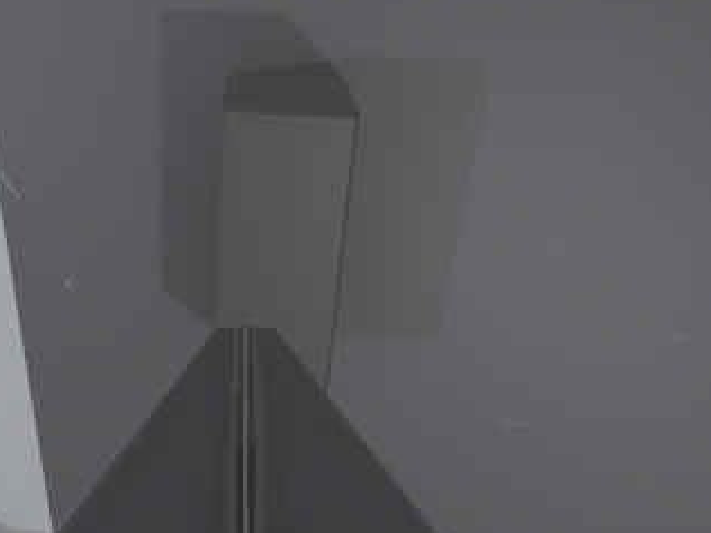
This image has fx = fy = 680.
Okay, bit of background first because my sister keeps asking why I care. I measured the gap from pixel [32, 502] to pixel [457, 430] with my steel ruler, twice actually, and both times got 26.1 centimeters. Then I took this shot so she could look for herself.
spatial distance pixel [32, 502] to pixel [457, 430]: 26.1 centimeters
